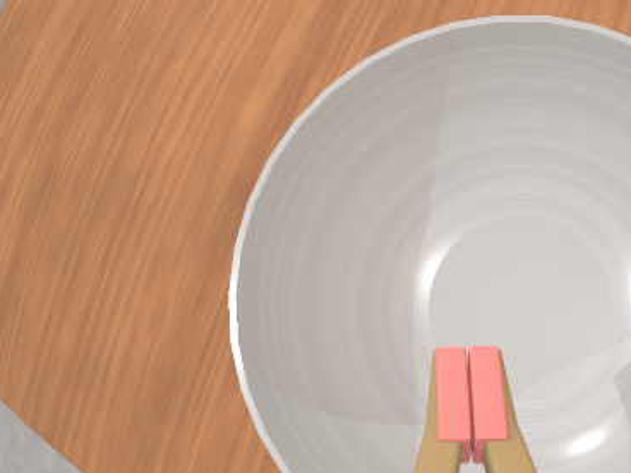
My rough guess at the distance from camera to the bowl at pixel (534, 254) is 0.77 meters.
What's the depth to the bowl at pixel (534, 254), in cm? 21.9
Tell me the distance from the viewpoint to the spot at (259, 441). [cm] 25.6
